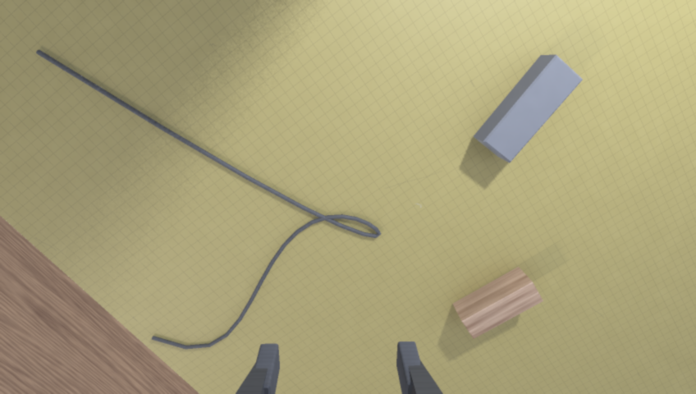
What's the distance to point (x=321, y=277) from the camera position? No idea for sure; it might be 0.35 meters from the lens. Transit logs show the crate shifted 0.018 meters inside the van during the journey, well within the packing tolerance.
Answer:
0.375 meters
